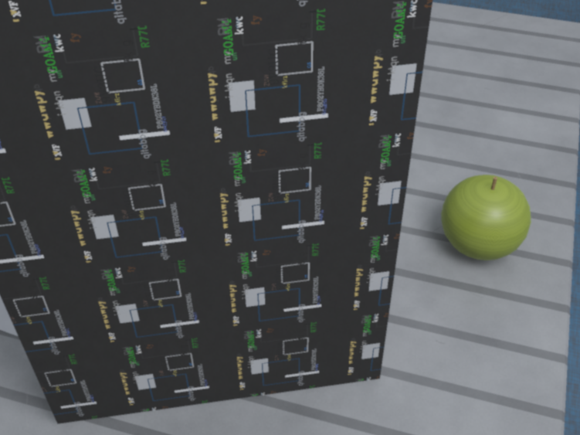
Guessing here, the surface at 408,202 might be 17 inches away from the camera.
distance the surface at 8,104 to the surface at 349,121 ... 5.4 inches.
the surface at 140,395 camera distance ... 17.9 inches.
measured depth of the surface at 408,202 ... 23.2 inches.
